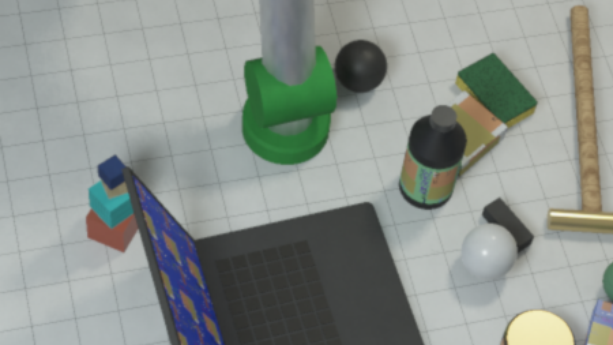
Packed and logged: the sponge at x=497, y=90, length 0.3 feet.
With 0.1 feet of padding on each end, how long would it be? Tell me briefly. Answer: It works out to 0.5 feet.
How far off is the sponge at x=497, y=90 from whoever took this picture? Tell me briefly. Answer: The depth at the sponge at x=497, y=90 is 6.3 feet.
